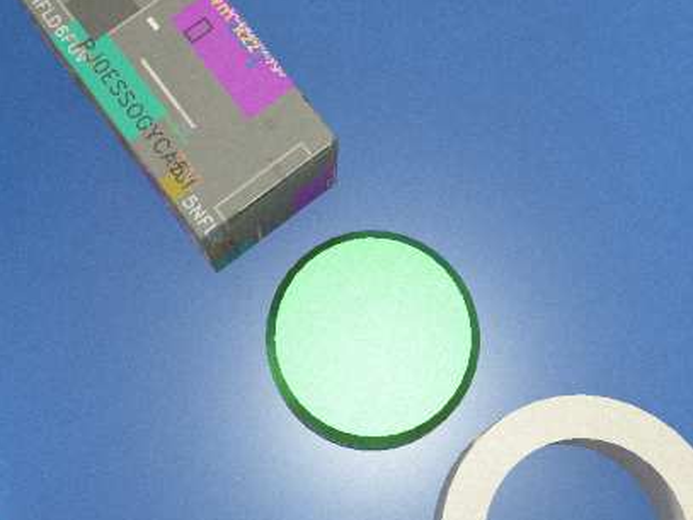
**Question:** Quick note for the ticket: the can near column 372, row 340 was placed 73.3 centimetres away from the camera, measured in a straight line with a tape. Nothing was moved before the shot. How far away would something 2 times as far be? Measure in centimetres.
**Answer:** Going by the figure you gave, it's 146.6 centimetres.

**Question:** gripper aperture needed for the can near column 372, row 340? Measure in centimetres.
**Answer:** Measured across, the can near column 372, row 340 comes to 11.8 centimetres.

